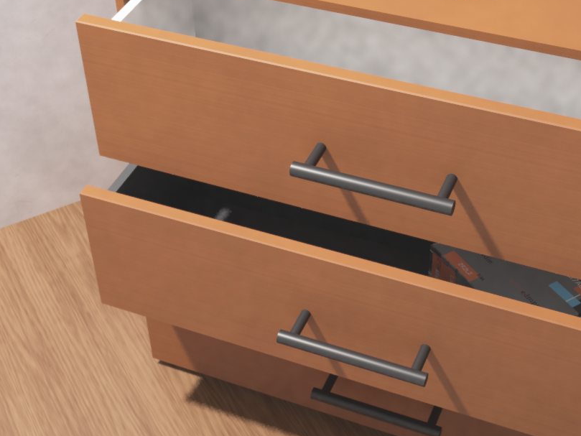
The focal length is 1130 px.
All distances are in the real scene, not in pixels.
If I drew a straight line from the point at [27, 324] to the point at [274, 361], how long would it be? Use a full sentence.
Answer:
The 3D distance between the point at [27, 324] and the point at [274, 361] comes to 29.1 centimetres.
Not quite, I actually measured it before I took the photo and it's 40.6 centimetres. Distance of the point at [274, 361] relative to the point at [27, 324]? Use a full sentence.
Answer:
Taking depth into account, the point at [27, 324] and the point at [274, 361] are 40.6 centimetres apart.
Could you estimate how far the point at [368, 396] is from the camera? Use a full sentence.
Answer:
The camera is separated from the point at [368, 396] by 142.6 centimetres.
